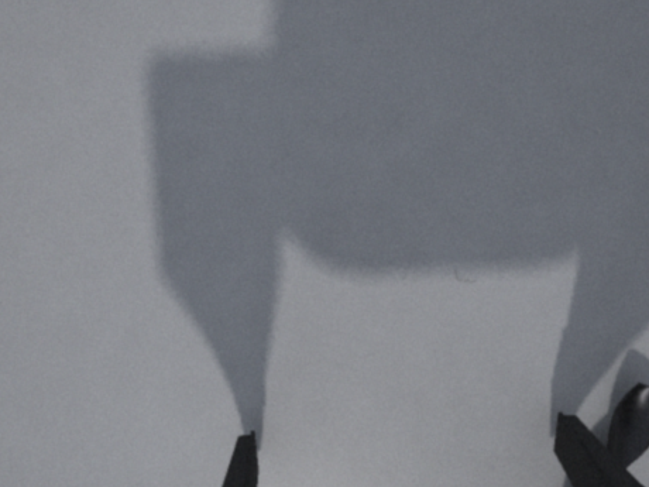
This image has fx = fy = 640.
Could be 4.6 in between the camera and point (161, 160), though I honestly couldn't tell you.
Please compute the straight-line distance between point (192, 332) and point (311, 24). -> Around 2.9 in.
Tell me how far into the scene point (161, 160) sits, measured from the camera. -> Around 5.6 in.
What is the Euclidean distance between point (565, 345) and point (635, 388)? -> Around 0.7 in.
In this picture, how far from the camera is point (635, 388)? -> Around 5.6 in.
